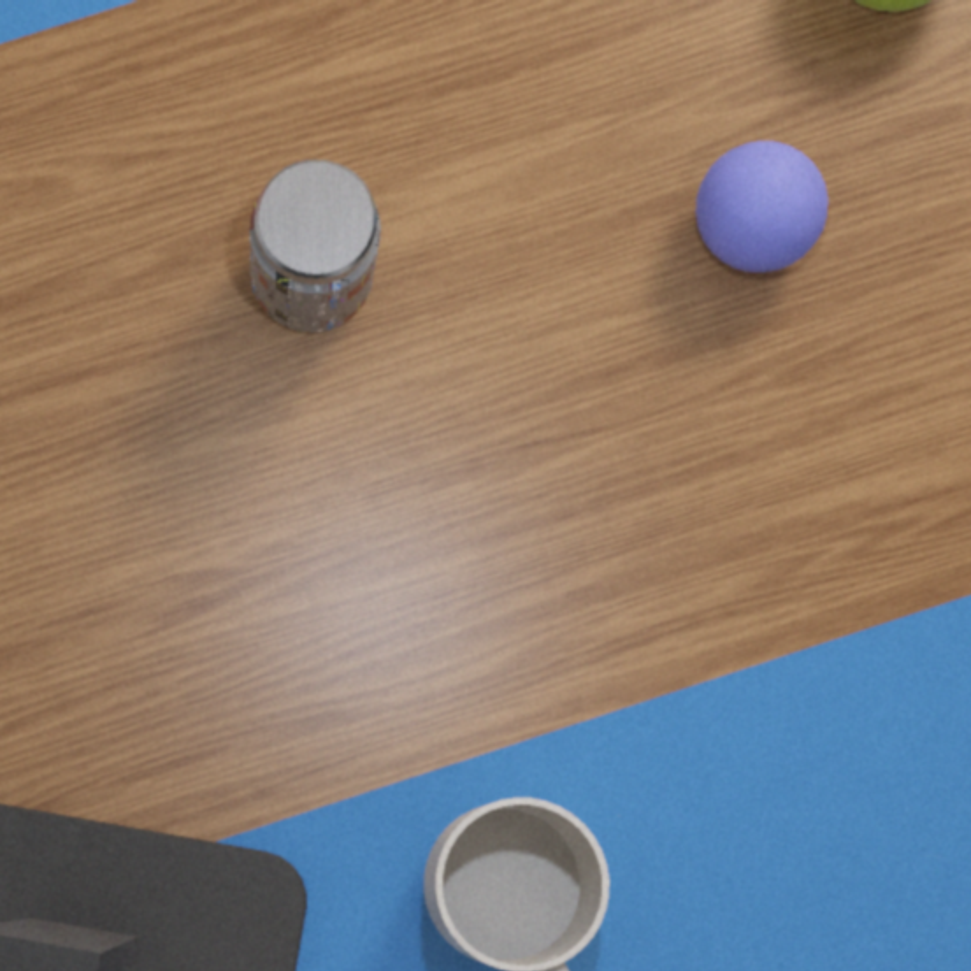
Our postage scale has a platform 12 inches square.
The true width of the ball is 2.5 inches.
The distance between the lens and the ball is 45.4 inches.
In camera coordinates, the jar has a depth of 43.7 inches.
